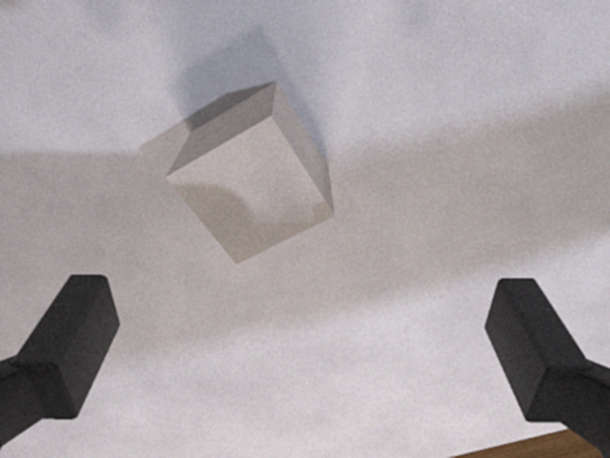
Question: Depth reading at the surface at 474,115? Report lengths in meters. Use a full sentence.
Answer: The surface at 474,115 is at a depth of 0.22 meters.

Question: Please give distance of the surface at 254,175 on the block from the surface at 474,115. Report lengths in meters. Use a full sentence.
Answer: A straight line from the surface at 254,175 on the block to the surface at 474,115 would be 0.111 meters long.

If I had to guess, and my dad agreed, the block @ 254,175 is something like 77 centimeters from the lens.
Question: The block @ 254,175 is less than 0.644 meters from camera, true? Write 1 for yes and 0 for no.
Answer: 1

